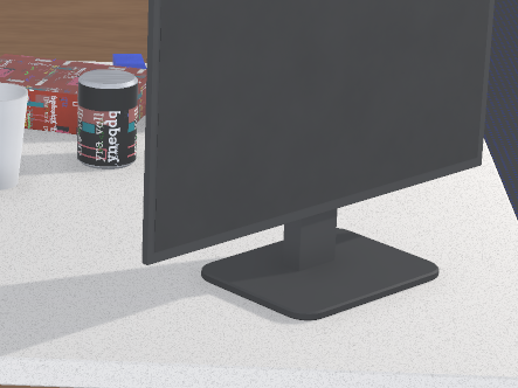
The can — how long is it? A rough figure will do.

12 cm

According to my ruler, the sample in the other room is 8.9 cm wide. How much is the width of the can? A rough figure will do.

7 cm

